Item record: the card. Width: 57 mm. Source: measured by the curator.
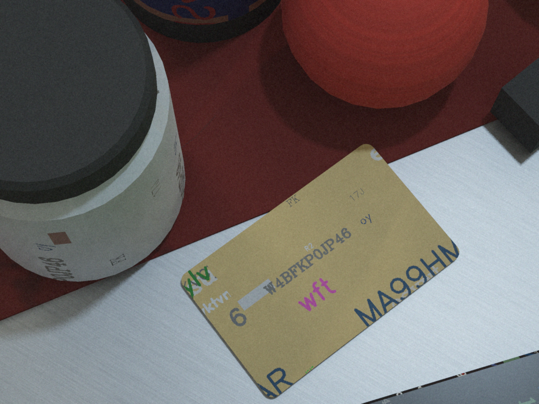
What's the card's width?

57 mm

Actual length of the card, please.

91 mm

